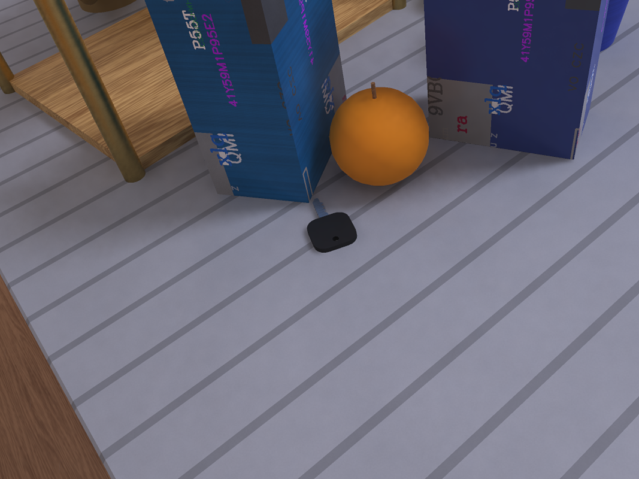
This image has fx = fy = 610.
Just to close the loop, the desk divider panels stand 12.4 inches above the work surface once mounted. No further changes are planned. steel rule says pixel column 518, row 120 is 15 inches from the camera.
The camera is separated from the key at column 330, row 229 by 14.6 inches.
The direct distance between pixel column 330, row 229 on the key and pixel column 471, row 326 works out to 4.2 inches.
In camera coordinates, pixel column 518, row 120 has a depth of 15 inches.
